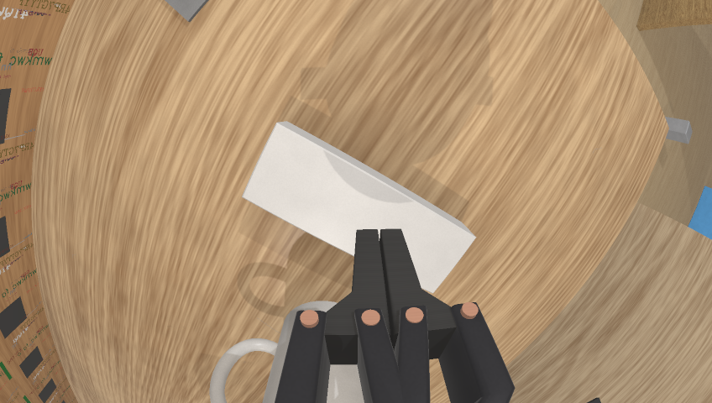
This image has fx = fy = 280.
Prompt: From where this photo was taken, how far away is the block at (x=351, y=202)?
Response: 147 mm

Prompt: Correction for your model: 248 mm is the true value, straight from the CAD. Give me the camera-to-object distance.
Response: 248 mm

